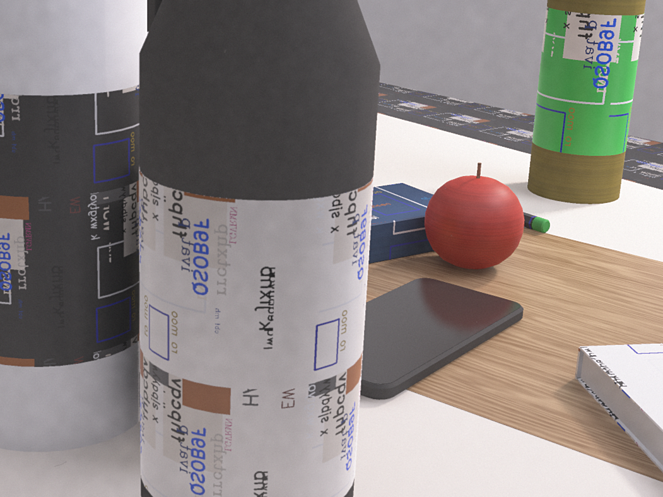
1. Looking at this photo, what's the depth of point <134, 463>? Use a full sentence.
Relative to the camera, point <134, 463> sits at a depth of 48.2 cm.
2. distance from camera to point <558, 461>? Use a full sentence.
Relative to the camera, point <558, 461> sits at a depth of 50.2 cm.
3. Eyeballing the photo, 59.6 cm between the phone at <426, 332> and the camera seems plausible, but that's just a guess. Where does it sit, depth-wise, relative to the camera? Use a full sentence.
The phone at <426, 332> is at a depth of 61.5 cm.
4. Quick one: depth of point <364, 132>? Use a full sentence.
Along the camera's viewing axis, point <364, 132> is 34.8 cm out.
